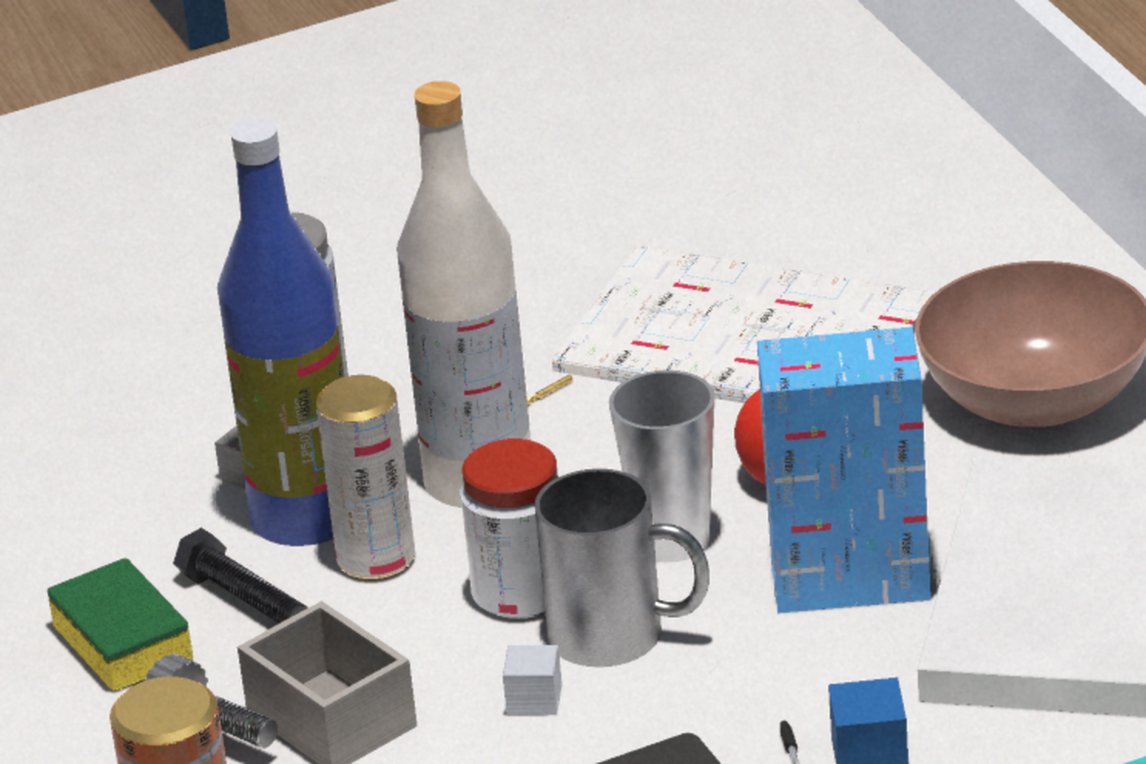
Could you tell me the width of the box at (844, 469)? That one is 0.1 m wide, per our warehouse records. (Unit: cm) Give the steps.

Physical span ≈ 10.0 cm (from the question)
So the width is 10.0 cm.
